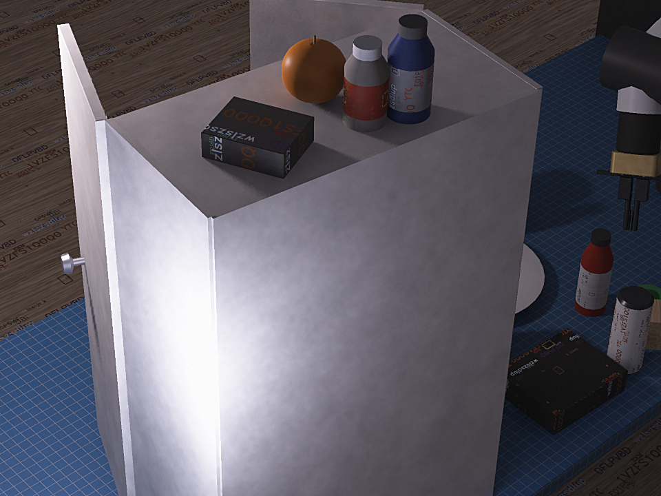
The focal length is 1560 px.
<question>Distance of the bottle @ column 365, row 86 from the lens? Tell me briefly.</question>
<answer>Roughly 1.6 m from the viewpoint.</answer>
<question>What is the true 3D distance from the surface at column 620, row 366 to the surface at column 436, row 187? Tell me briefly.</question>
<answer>Straight line: 0.7 m.</answer>
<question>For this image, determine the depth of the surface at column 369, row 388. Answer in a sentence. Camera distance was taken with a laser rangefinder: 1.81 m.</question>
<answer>The camera is 1.81 m from the surface at column 369, row 388.</answer>
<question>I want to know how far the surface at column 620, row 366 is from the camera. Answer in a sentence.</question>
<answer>It's 2.26 m away.</answer>
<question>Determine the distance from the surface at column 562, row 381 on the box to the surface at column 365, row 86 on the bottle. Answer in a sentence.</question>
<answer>It comes to 0.79 m.</answer>
